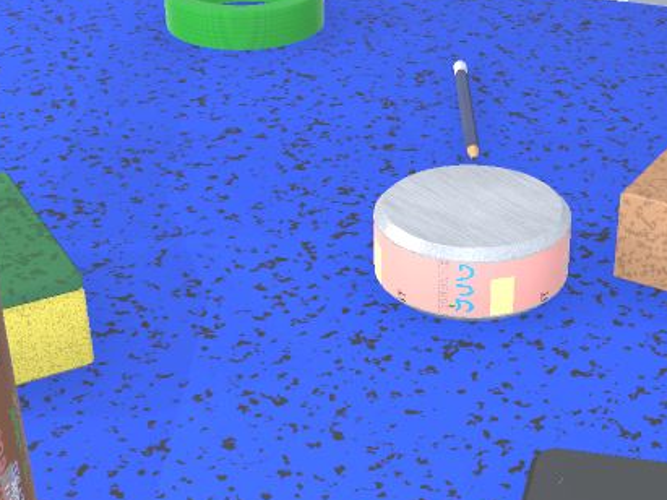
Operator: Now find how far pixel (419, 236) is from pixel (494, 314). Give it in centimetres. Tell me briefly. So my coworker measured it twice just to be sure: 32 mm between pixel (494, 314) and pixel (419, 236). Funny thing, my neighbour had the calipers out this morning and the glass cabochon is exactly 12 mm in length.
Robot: I get 3.2 cm.
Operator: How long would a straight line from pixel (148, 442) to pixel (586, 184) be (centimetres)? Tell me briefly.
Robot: 19.9 cm
